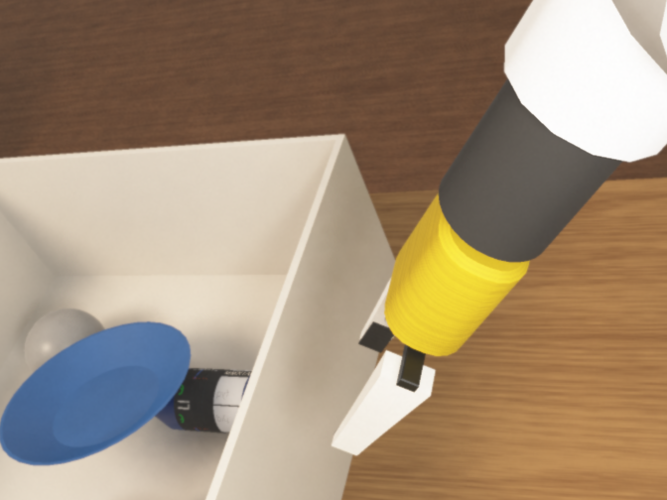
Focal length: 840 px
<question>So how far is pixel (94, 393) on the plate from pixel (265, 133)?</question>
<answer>180.2 centimetres.</answer>
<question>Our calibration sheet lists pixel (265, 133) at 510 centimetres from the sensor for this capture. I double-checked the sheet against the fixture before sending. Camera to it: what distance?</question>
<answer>510 centimetres.</answer>
